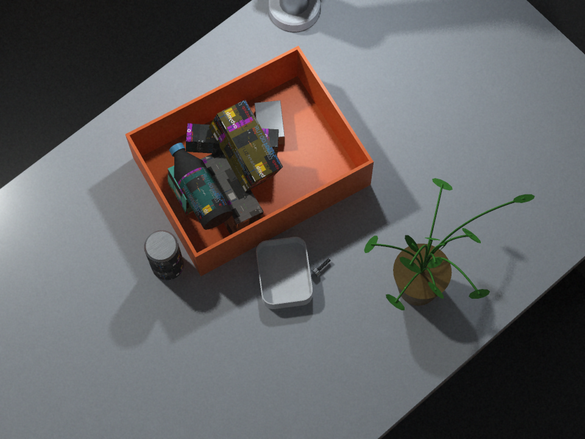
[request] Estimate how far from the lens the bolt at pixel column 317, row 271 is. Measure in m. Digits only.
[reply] 2.38
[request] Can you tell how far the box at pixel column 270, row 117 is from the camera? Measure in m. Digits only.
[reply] 2.47
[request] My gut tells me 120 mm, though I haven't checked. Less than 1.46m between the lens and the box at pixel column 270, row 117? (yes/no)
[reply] no
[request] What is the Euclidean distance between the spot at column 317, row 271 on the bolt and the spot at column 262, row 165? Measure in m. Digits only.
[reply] 0.25
